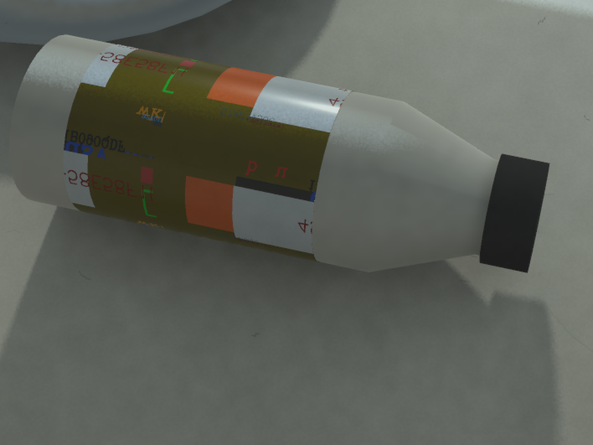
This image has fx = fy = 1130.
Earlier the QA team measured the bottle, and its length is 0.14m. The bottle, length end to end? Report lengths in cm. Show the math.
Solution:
Actual size = 14.0 cm (given)
Answer: 14.0 cm
